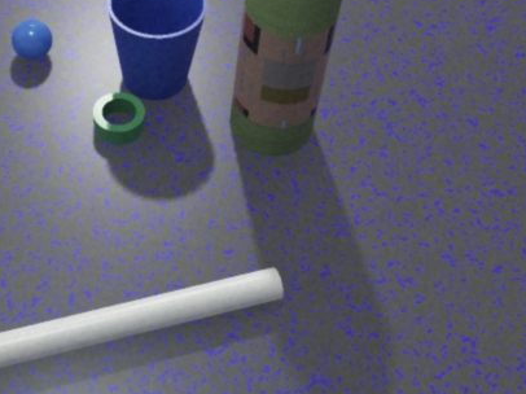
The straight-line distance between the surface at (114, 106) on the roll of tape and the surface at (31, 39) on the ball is 0.1 m.
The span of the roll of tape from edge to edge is 0.05 m.
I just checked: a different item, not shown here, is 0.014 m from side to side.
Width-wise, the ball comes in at 0.04 m.
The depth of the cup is 0.92 m.
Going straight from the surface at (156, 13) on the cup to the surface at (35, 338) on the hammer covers 0.34 m.
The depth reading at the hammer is 0.73 m.
